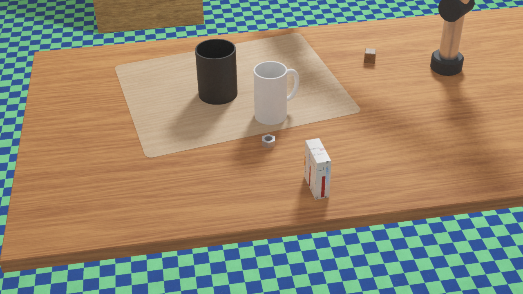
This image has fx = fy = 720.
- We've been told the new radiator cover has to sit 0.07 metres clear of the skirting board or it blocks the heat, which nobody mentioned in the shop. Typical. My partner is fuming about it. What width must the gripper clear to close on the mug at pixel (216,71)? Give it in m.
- around 0.08 metres
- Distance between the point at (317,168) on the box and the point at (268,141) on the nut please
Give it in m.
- around 0.19 metres
